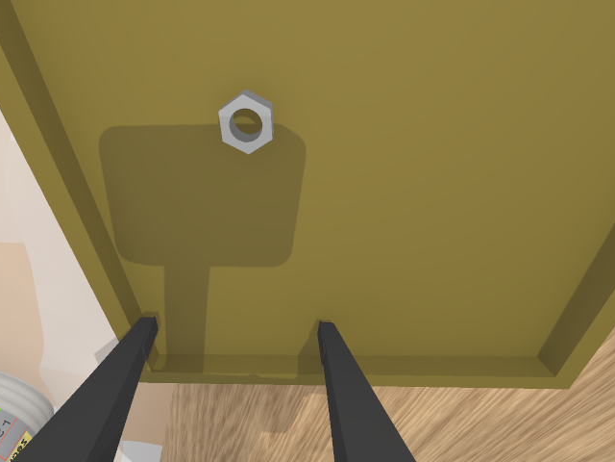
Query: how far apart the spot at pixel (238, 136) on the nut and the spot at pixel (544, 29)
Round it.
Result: 7 cm
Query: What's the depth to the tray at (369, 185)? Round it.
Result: 10 cm
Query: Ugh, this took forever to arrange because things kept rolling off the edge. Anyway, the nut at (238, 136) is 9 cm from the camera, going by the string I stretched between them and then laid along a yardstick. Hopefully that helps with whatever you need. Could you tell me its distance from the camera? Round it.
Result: 9 cm
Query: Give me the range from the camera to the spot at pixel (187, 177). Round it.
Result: 10 cm
